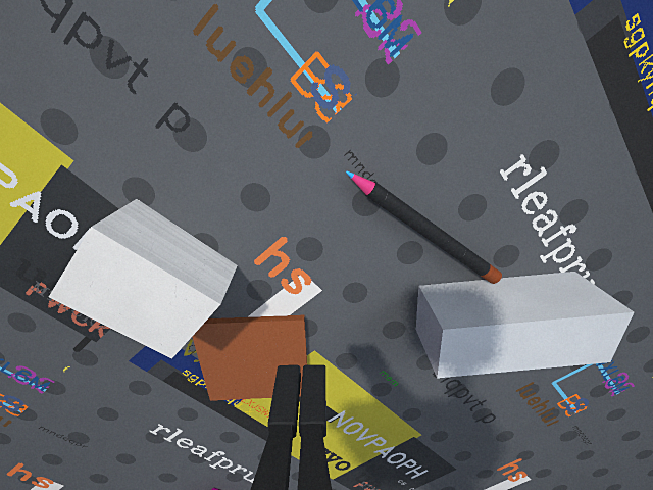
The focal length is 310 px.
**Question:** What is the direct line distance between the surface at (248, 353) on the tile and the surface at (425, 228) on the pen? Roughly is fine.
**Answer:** 15cm

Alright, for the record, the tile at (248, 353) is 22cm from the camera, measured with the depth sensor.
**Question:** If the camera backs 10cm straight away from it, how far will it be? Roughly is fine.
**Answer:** 32cm

